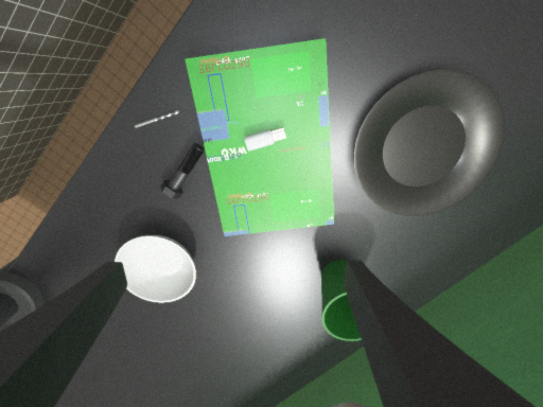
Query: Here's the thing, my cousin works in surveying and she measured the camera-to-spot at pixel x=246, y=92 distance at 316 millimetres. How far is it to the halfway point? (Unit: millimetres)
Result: 158 millimetres.
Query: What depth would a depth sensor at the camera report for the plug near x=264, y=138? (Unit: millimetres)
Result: 322 millimetres.
